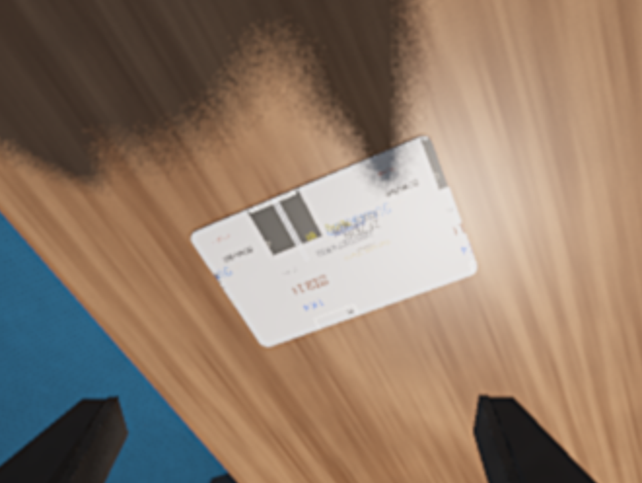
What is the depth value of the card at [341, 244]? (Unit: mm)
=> 171 mm
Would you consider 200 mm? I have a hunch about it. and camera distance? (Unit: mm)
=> 171 mm
